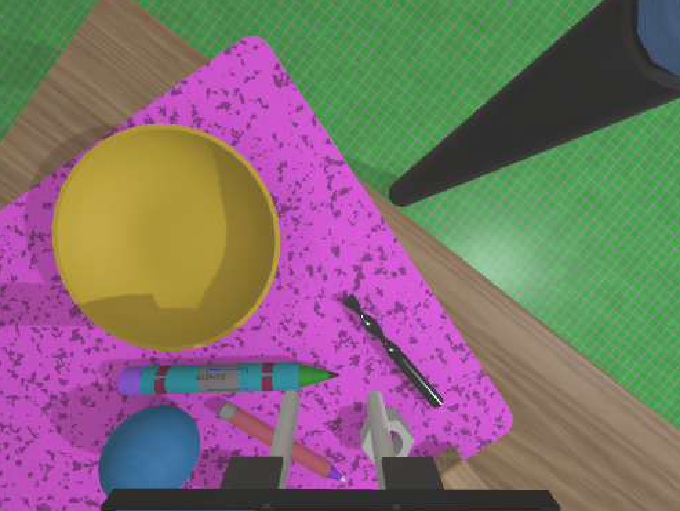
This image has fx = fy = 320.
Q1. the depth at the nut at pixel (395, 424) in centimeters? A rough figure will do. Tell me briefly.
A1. 22 centimeters, roughly.

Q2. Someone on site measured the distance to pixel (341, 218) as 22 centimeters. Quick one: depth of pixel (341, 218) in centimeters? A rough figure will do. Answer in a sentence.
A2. That's 22 centimeters.

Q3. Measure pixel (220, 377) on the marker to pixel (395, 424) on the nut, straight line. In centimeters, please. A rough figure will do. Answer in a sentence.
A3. I get 12 centimeters.

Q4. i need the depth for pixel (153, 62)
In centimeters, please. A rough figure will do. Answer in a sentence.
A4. That's 21 centimeters.

